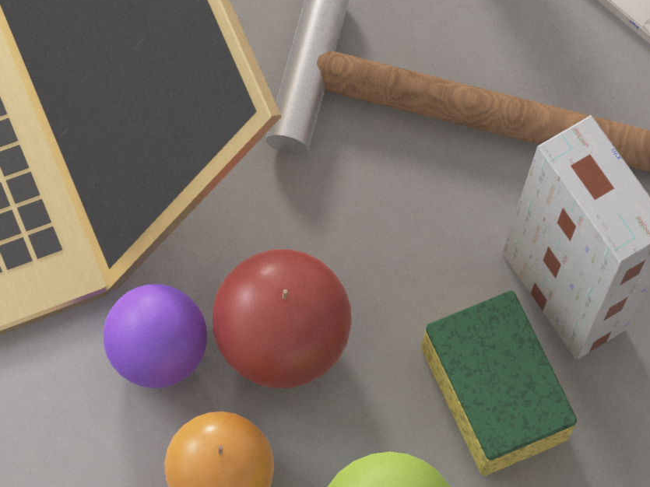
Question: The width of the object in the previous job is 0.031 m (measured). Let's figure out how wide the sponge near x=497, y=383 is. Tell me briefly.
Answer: Roughly 0.07 m.

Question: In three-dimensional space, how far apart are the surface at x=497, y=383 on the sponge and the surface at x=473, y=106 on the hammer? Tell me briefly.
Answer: Roughly 0.18 m.

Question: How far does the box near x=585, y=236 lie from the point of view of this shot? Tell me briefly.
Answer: Roughly 1.49 m.

